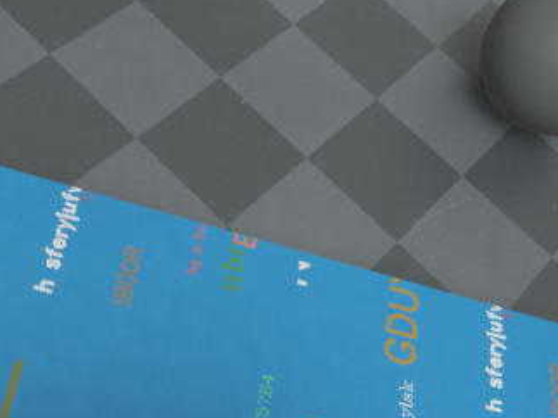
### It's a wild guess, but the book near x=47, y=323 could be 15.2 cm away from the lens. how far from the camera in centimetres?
15.6 cm

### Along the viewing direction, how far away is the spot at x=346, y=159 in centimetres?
21.7 cm

